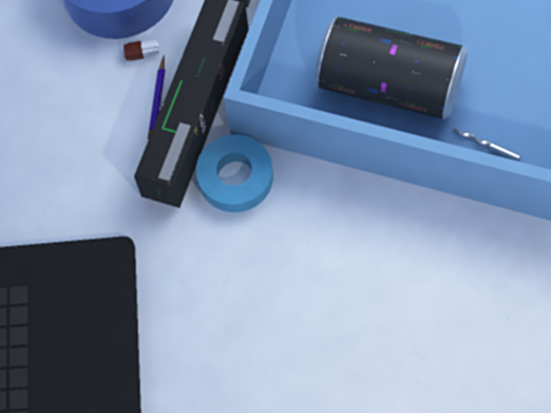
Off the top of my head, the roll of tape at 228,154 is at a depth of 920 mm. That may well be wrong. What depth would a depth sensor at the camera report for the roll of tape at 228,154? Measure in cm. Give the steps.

Actual size ≈ 6.8 cm
Endpoints: (196, 173), (272, 173)
Size in the image = 272 − 196 = 76 px
Focal length ≈ 1250 px
Depth = focal length × actual size / size in the image = 1250 × 6.8 / 76 = 111.8 cm
